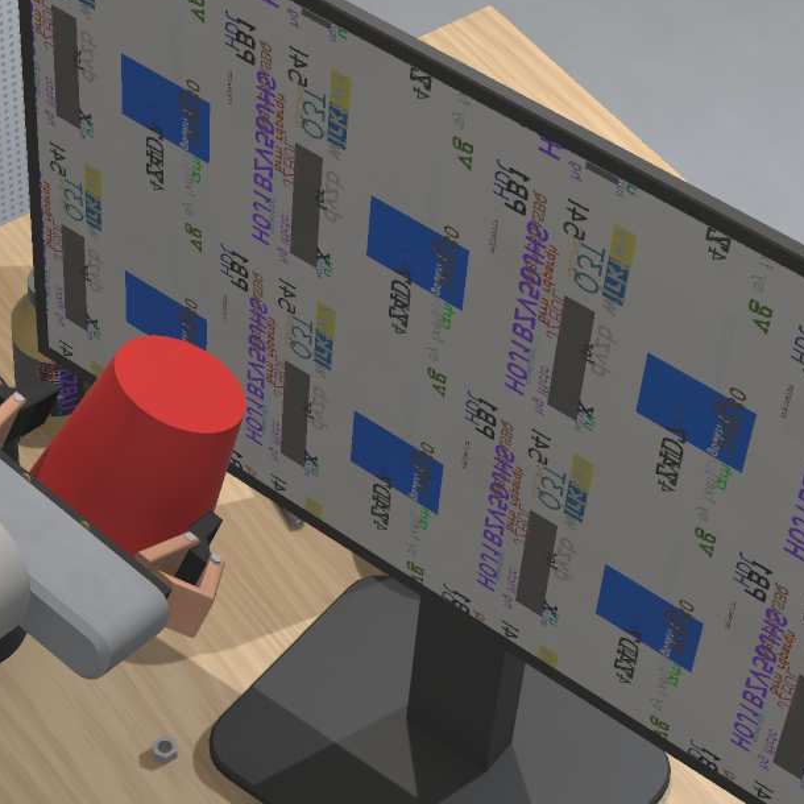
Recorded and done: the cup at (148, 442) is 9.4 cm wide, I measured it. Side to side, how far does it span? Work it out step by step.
Physical size: about 9.4 cm, as given
There's nothing to calculate: the width is 9.4 cm.
